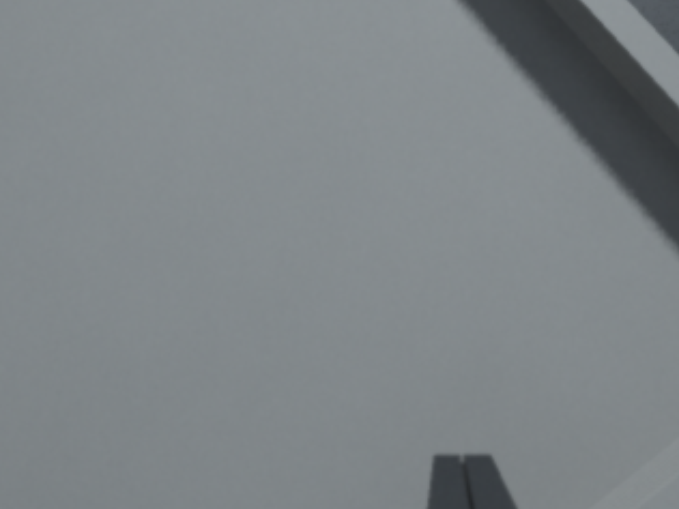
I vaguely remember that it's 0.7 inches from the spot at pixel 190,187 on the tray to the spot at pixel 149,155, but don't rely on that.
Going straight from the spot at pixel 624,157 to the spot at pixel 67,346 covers 5.7 inches.
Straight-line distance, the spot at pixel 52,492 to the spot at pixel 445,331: 4.1 inches.
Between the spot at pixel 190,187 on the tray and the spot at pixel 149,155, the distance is 0.6 inches.
